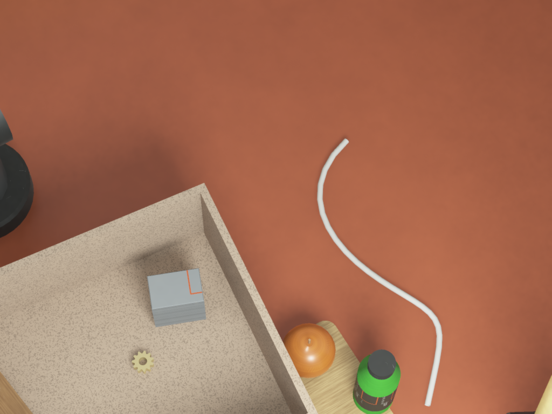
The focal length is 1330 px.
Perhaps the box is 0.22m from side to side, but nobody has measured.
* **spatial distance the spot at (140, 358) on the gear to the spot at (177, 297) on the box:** 0.09m
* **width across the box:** 0.06m
